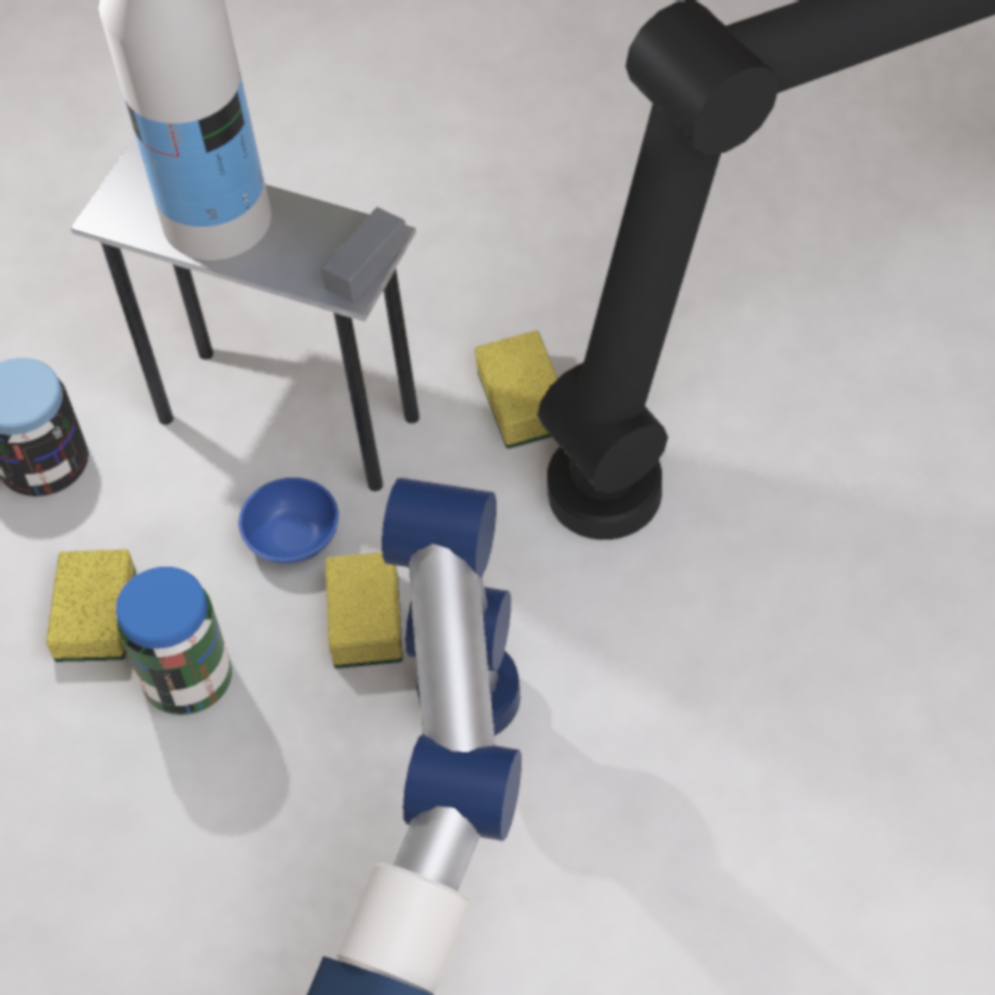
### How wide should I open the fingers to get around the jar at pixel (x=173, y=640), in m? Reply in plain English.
For the jar at pixel (x=173, y=640), the width is 0.07 m.

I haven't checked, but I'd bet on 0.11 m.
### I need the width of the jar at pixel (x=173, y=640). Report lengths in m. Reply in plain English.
The width of the jar at pixel (x=173, y=640) is 0.07 m.

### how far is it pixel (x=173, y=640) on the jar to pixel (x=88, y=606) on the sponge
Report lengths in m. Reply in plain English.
As the crow flies, pixel (x=173, y=640) on the jar to pixel (x=88, y=606) on the sponge is 0.15 m.

